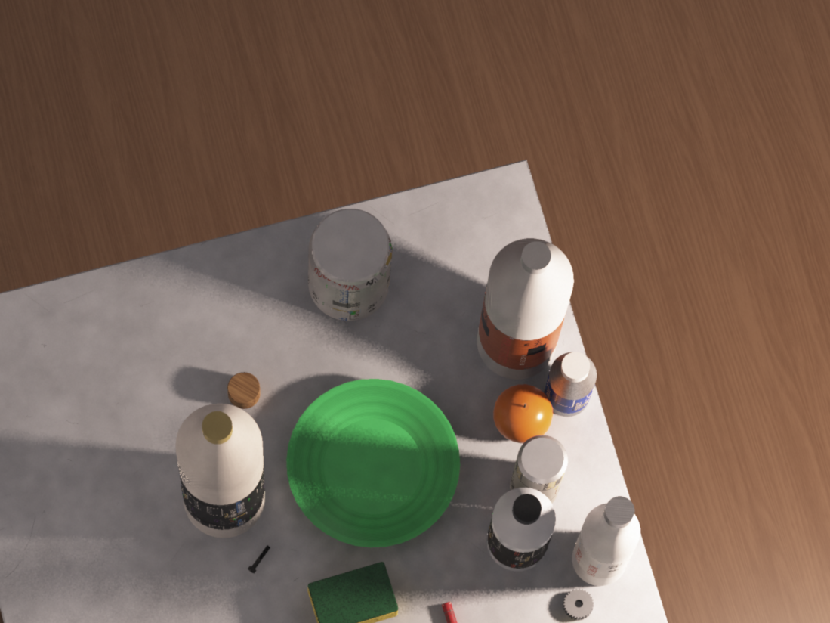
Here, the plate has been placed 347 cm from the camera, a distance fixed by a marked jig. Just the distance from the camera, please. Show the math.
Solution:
Distance from the camera ≈ 347.0 cm, as given
There's nothing to calculate: the depth is 347.0 cm.
